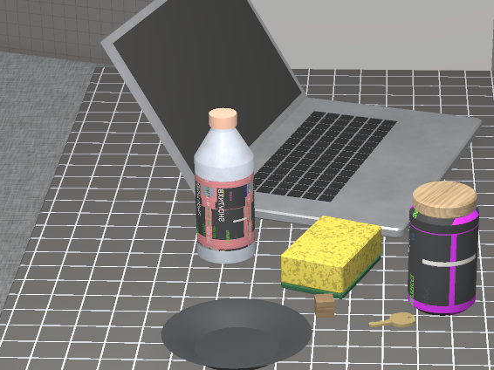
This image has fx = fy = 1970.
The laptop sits 2.5 metres from the camera.
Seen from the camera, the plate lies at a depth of 2.02 metres.
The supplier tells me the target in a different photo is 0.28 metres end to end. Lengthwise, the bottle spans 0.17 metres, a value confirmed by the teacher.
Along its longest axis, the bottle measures 0.17 metres.
